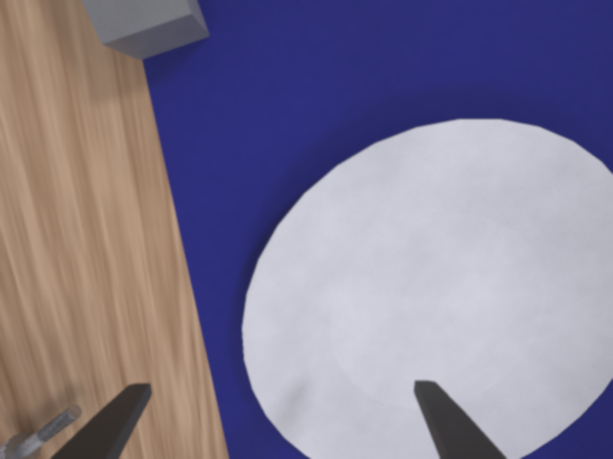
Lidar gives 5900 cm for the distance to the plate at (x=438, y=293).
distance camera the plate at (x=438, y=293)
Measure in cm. About 19.2 cm, going by the photo. Is 5900 cm a typo?
